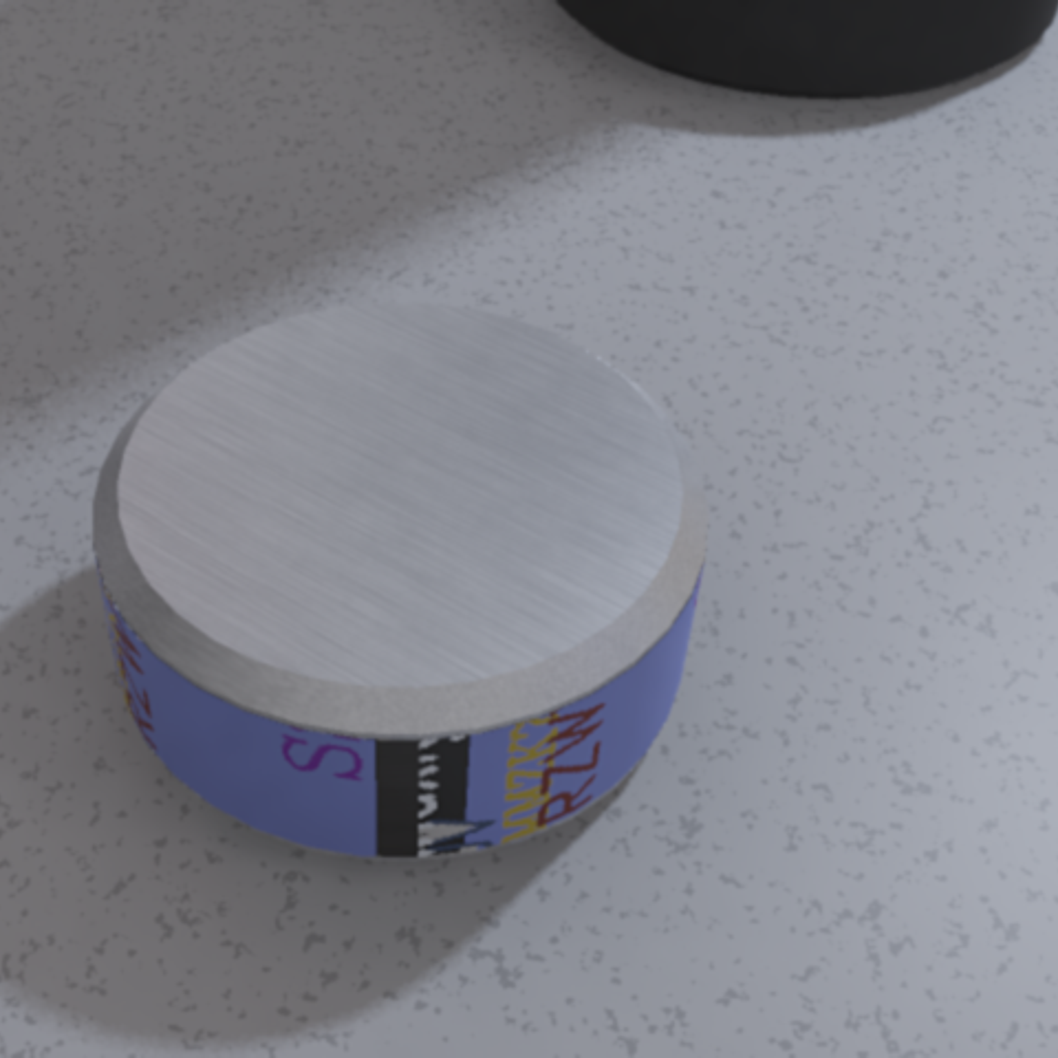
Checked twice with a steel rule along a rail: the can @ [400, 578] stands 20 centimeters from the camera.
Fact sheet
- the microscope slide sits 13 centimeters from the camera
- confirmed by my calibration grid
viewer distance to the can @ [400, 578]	20 centimeters
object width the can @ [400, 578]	7.8 centimeters
